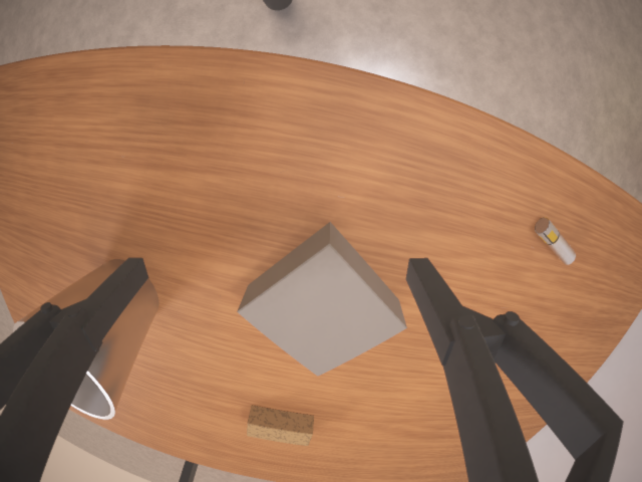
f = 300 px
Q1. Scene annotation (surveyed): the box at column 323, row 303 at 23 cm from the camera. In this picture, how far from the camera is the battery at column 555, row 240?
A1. 22.4 cm.

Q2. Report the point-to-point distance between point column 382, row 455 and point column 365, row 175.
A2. 48 cm.

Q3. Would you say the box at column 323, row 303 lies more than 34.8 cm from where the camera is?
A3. No.

